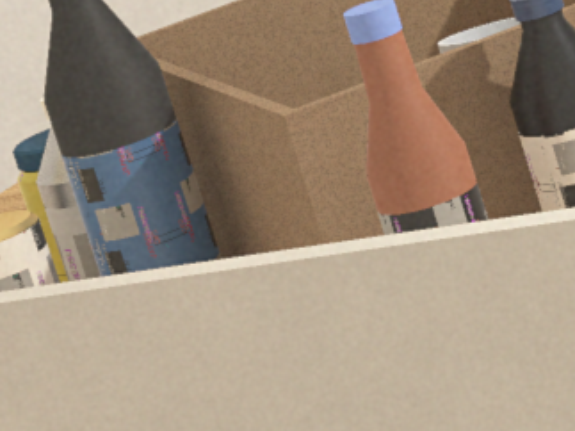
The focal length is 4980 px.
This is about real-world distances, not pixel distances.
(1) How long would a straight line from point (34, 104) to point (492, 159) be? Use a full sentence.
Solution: The direct distance between point (34, 104) and point (492, 159) works out to 3.07 m.
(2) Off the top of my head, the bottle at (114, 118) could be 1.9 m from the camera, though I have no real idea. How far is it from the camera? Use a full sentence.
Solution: The camera sees the bottle at (114, 118) at a depth of 3.09 m.
